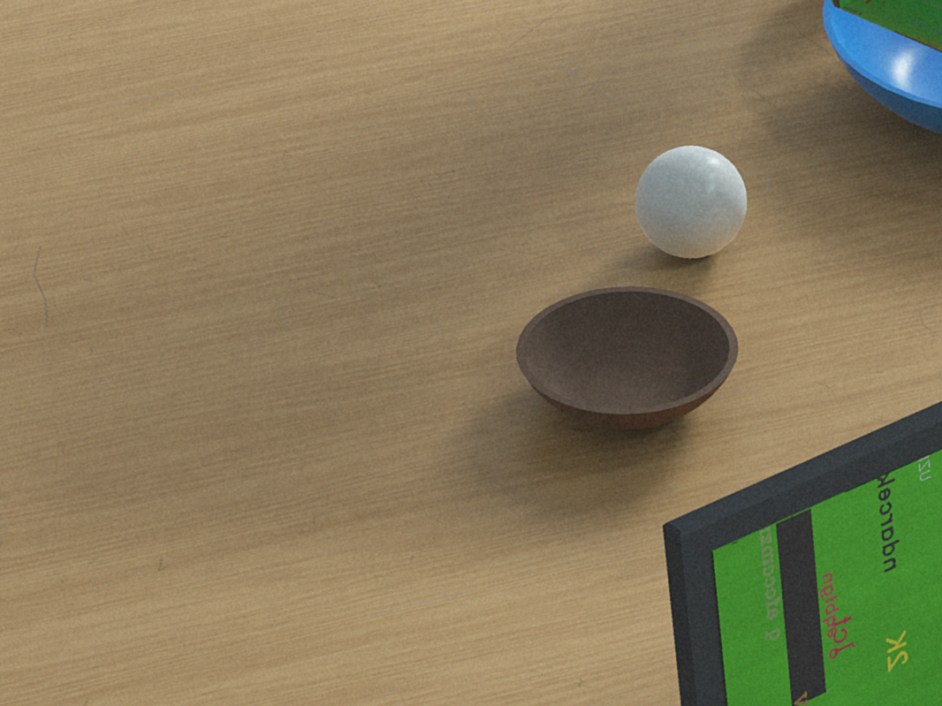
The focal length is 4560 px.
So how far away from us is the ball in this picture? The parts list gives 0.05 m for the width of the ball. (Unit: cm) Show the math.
Real size ≈ 5.0 cm (your figure)
Endpoints: (635, 201), (746, 201)
Size in the image = 746 − 635 = 111 px
Distance from the camera = focal length × real size ÷ size in the image = 4560 × 5.0 ÷ 111 = 205.4 cm
